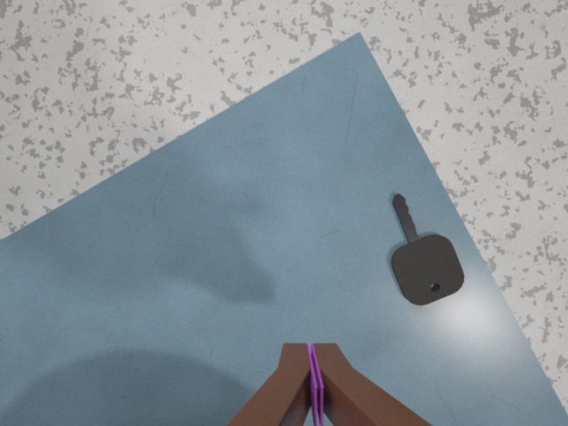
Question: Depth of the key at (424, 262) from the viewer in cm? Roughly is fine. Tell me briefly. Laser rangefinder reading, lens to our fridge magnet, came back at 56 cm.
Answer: Close to 14 cm.

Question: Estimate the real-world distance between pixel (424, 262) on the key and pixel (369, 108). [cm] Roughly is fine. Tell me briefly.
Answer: Around 7 cm, point to point.

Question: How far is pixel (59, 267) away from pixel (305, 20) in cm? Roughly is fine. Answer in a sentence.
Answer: It comes to 15 cm.

